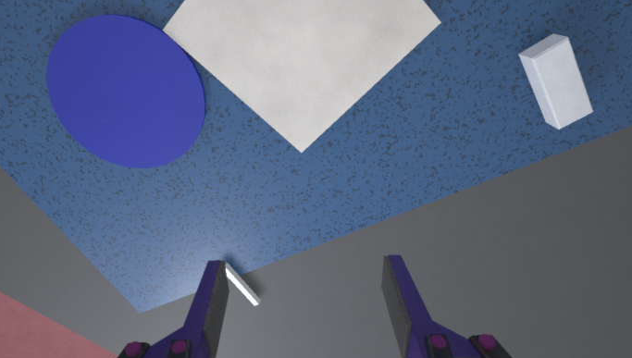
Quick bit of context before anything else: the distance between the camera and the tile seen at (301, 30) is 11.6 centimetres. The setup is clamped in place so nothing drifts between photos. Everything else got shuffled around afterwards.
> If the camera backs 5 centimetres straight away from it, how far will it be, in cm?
16.6 centimetres.
